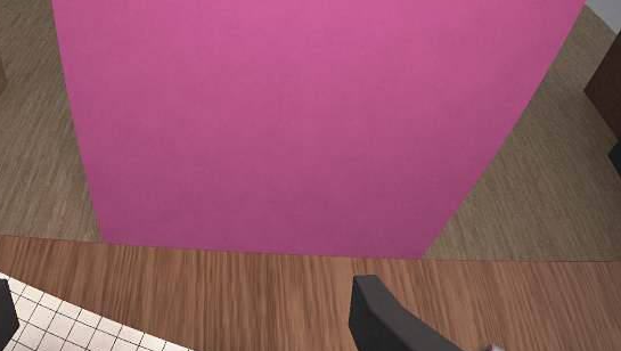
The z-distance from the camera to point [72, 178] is 134.9 centimeters.
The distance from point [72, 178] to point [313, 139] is 104.2 centimeters.
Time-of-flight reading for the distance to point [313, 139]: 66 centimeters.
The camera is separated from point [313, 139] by 66 centimeters.
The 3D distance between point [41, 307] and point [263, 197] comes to 54.4 centimeters.
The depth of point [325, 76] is 57.7 centimeters.
